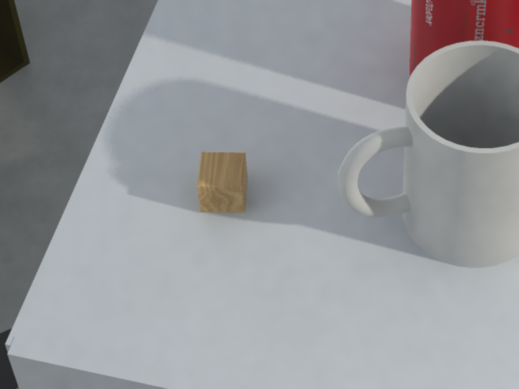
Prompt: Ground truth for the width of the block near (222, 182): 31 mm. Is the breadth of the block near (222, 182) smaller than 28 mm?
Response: no

